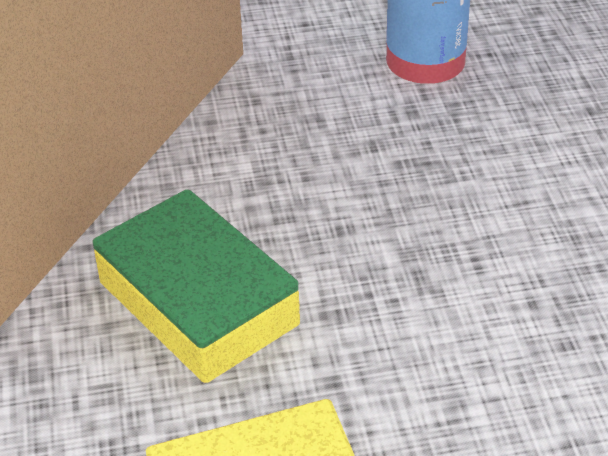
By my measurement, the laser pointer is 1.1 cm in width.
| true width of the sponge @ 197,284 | 6.9 cm |
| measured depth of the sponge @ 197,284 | 64.1 cm |
